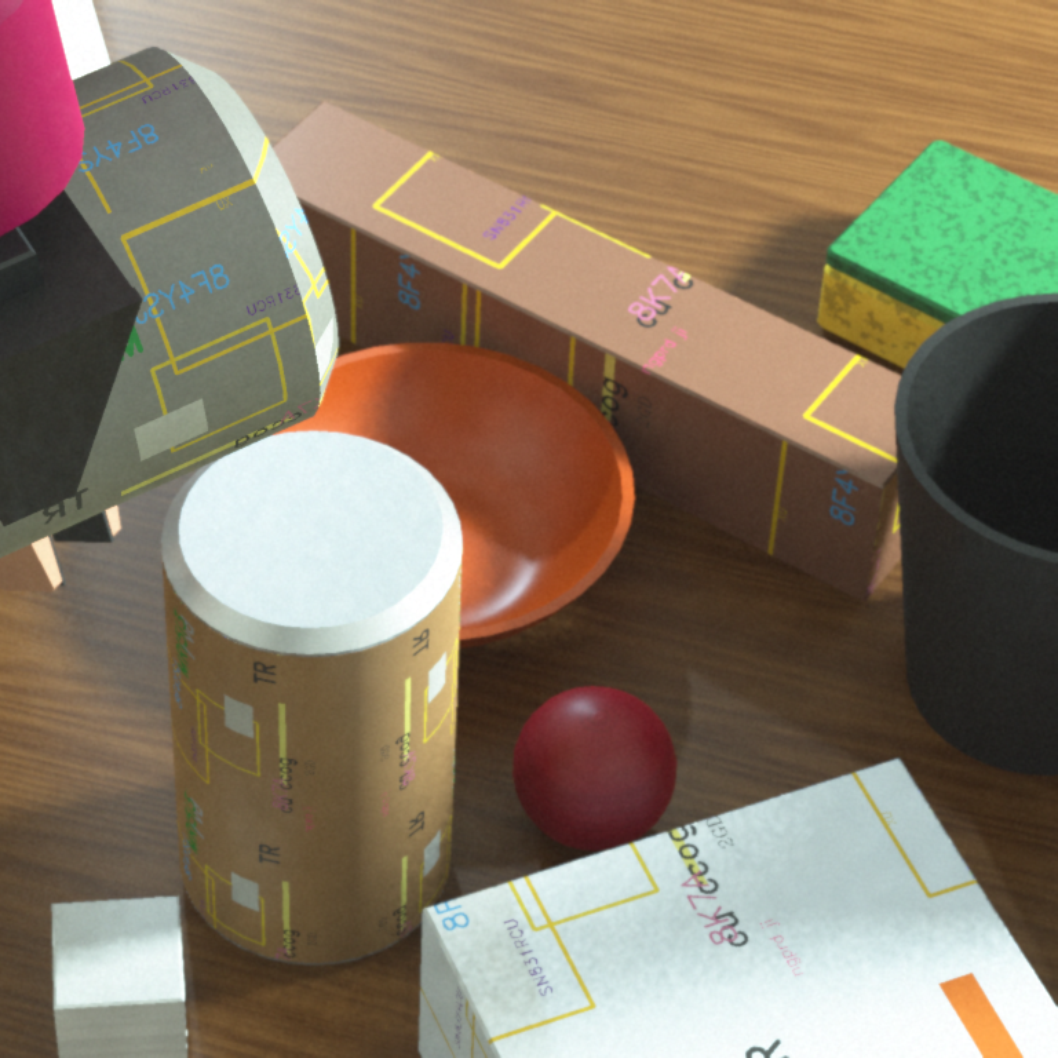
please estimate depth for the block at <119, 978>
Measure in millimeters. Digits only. 805
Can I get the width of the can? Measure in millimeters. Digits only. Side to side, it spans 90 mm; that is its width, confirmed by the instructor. 90
